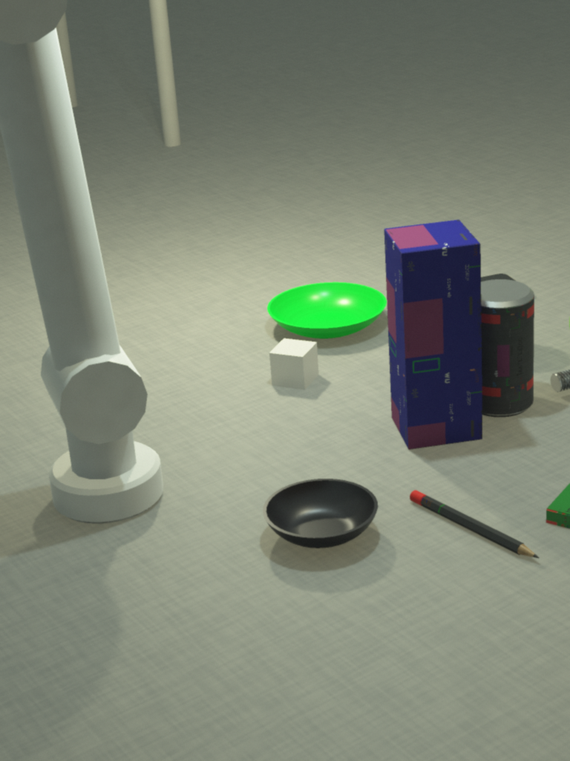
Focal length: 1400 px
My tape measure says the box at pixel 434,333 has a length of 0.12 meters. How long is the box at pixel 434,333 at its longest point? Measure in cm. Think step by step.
Real size = 12.0 cm (your figure)
There's nothing to calculate: the length is 12.0 cm.
